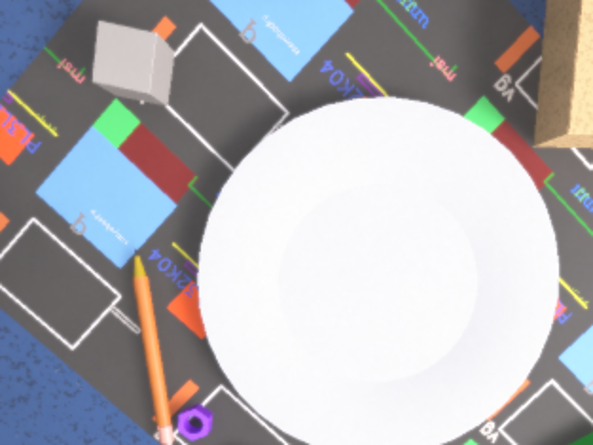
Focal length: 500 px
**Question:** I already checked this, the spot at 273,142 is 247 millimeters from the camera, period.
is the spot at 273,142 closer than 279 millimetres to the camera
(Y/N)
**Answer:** Y

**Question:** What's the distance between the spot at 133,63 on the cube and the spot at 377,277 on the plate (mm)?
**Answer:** 145 millimetres

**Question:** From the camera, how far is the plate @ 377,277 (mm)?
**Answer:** 251 millimetres

